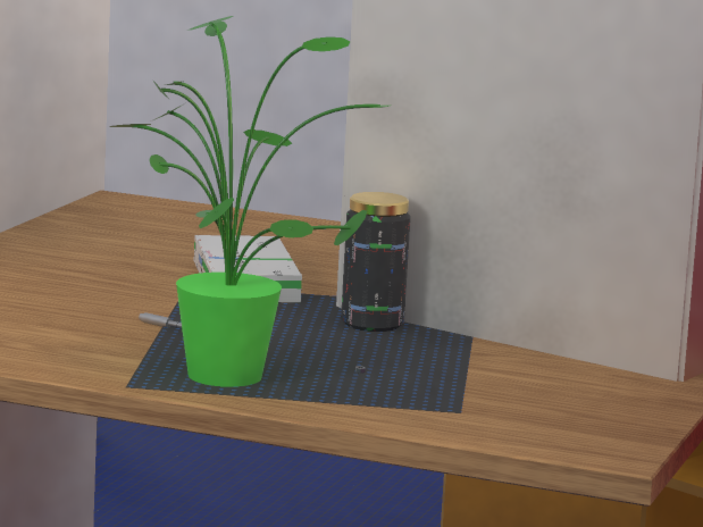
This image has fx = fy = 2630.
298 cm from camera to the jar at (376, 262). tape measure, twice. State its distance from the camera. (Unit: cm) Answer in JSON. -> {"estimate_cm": 298}
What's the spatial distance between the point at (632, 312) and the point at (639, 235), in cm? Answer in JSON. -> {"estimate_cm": 9}
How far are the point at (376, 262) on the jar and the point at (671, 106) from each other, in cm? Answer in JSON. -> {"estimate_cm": 39}
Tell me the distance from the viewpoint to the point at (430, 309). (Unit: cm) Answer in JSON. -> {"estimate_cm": 303}
